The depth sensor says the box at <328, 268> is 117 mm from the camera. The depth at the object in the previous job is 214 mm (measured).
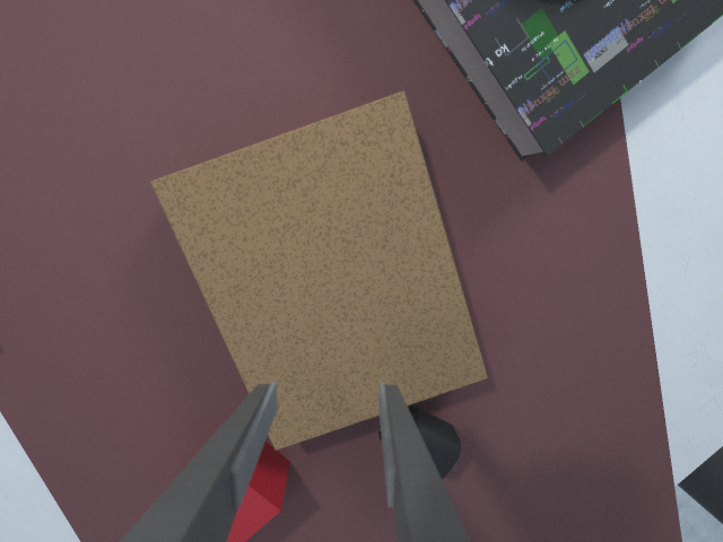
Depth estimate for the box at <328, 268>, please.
117 mm

